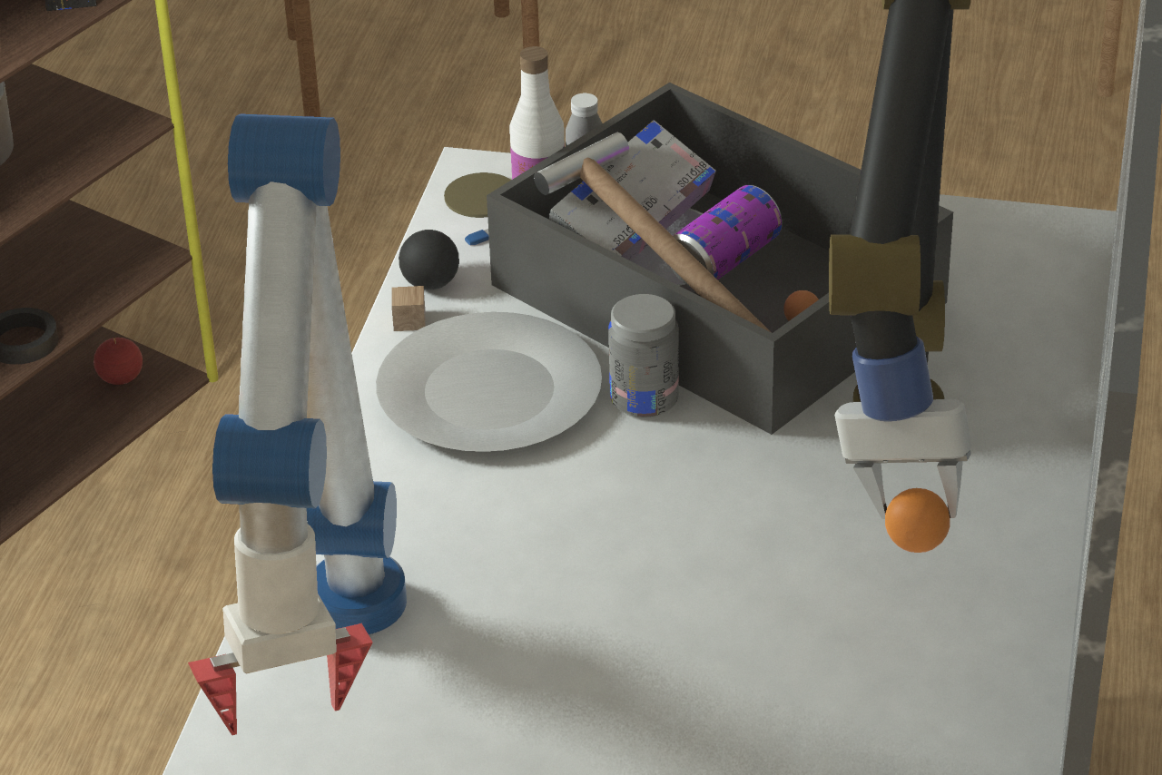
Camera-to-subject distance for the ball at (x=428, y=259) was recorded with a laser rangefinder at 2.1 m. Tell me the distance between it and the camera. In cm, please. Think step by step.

Distance ≈ 210.0 cm (given)
Answer: 210.0 cm
